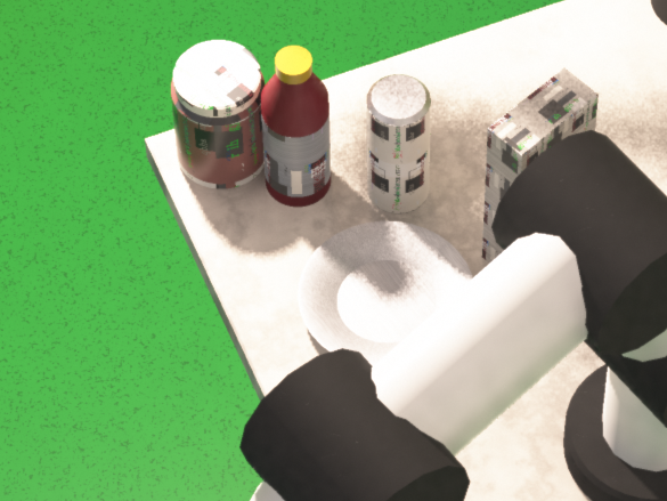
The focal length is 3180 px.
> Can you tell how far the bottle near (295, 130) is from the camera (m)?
2.63
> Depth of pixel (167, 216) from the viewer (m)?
3.65
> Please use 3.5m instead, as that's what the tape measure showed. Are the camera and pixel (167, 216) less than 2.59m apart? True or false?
false
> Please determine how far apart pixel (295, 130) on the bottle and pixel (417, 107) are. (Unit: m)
0.1
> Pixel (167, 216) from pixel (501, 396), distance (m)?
1.43
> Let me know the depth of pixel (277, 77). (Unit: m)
2.51
